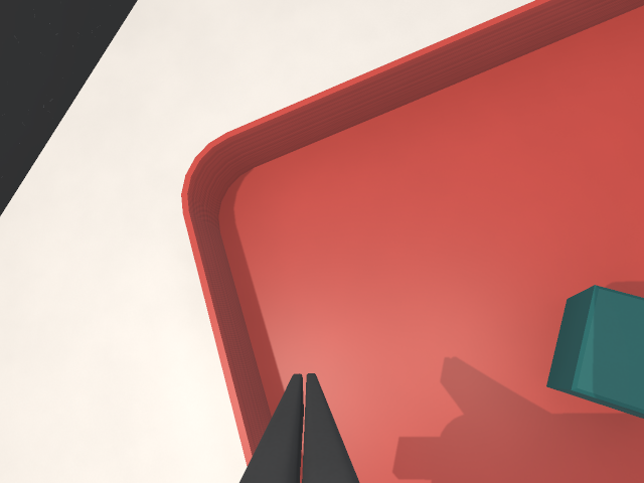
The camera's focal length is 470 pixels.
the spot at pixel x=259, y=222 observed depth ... 26.3 centimeters
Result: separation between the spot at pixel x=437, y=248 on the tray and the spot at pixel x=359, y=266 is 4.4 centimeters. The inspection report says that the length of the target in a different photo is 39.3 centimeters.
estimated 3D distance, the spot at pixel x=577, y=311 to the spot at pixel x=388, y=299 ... 9.1 centimeters
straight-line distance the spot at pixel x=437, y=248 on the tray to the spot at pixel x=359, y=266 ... 4.4 centimeters
